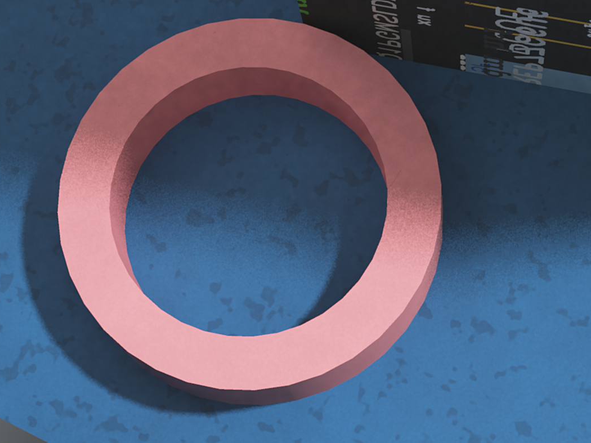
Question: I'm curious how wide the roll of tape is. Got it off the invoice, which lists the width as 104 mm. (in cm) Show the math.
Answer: Actual size = 10.4 cm (as stated)
Answer: 10.4 cm
